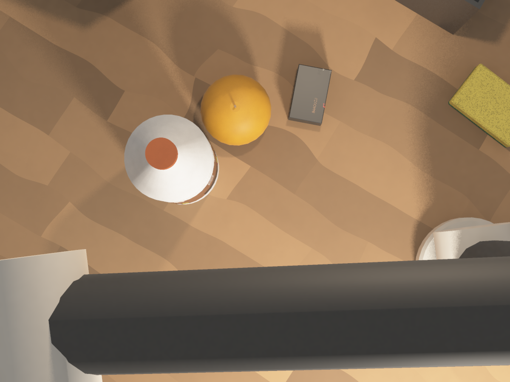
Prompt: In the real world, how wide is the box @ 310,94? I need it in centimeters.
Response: About 4 centimeters

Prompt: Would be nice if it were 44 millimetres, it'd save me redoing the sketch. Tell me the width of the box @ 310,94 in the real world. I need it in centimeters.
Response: About 4 centimeters

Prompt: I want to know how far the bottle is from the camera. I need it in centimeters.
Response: About 109.3 centimeters

